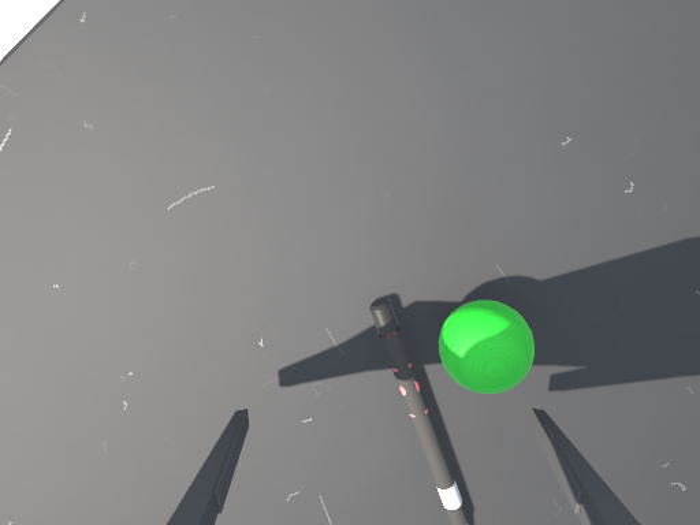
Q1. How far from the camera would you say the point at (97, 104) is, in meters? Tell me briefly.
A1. Maybe 0.152 m.

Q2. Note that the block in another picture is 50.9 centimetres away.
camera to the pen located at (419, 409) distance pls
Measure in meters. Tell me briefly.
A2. It's roughly 0.174 m from the lens.

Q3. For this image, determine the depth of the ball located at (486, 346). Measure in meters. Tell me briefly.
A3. The ball located at (486, 346) sits about 0.143 m away.

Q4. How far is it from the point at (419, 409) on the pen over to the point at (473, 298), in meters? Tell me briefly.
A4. About 0.043 m.

